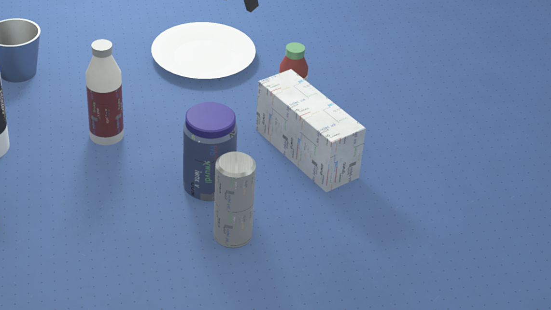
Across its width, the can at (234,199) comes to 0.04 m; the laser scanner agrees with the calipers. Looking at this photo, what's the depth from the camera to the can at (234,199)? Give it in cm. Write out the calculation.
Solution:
Real span ≈ 4.0 cm (given)
Edges: (214, 199), (253, 200)
Apparent span = √((253 - 214)² + (200 - 199)²) = 39 px
Focal length ≈ 980 px
Distance from the camera = focal length × real span / apparent span = 980 × 4.0 / 39 = 100.5 cm
